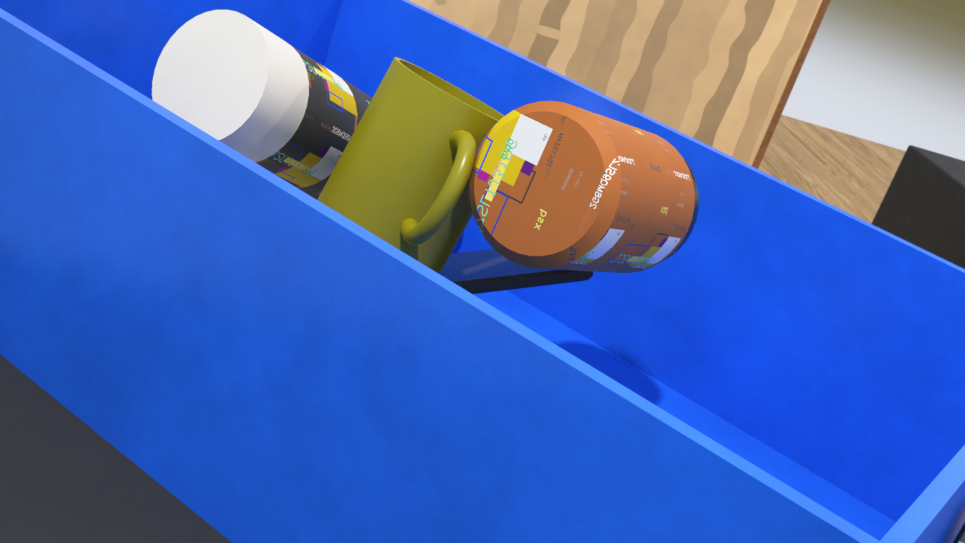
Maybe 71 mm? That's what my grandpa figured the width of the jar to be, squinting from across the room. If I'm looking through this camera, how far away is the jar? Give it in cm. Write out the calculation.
Actual size ≈ 8.0 cm
Edges: (557, 269), (610, 118)
Size in the image = √((610 - 557)² + (269 - 118)²) = 160 px
Focal length ≈ 1230 px
Depth = focal length × actual size / size in the image = 1230 × 8.0 / 160 = 61.5 cm
